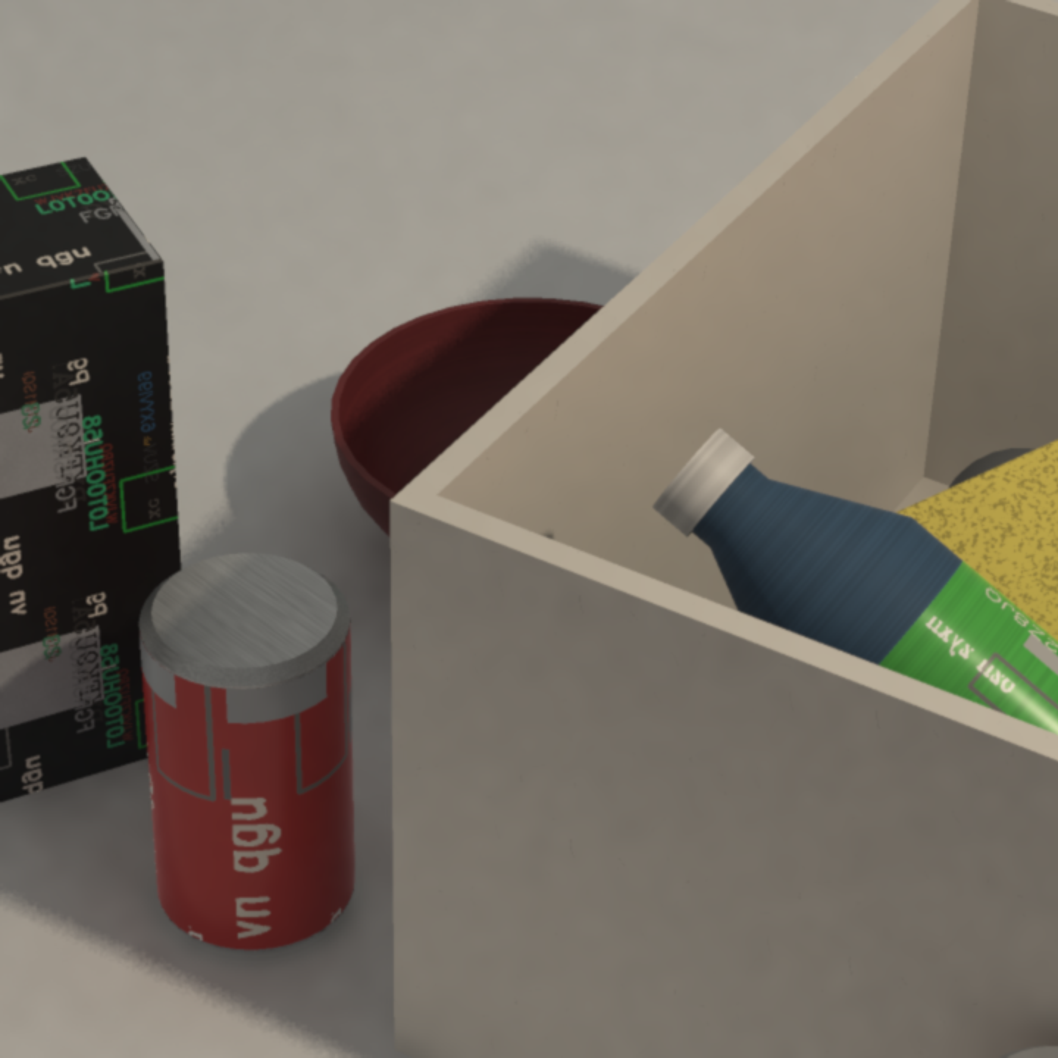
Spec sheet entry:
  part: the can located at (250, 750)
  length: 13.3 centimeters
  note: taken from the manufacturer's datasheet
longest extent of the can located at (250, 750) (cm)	13.3
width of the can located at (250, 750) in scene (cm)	6.4
